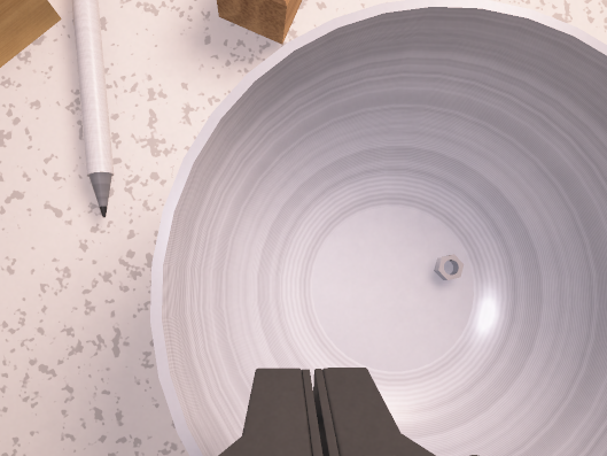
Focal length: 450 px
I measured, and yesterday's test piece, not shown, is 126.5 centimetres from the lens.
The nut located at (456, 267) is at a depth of 19.2 centimetres.
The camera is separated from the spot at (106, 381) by 17.9 centimetres.
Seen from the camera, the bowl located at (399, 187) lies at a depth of 19.4 centimetres.
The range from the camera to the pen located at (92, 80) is 18.1 centimetres.
